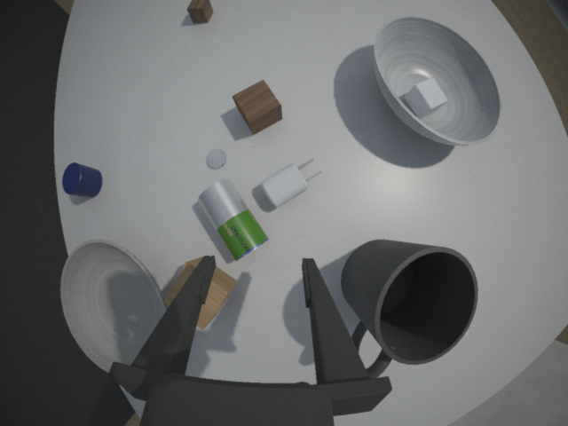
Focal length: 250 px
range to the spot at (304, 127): 9 in
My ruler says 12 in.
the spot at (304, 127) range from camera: 12 in
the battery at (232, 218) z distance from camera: 10 in
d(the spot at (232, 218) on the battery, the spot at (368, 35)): 14 in
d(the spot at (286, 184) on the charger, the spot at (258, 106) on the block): 4 in
